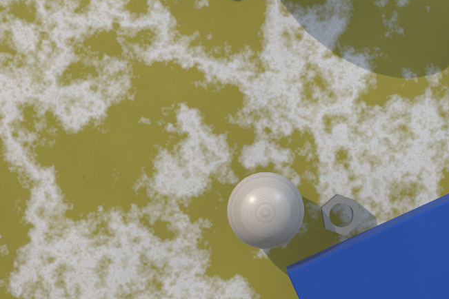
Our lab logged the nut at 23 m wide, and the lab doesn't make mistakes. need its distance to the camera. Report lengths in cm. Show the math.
23 m can't be right, so I'll go by the picture.
Physical size ~ 2.3 cm
Edge pixels: (320, 207), (361, 221)
Apparent size = sqrt((361 - 320)**2 + (221 - 207)**2) = 43 px
Focal length ~ 960 px
Distance from the camera = focal length * physical size / apparent size = 960 * 2.3 / 43 = 51.3 cm
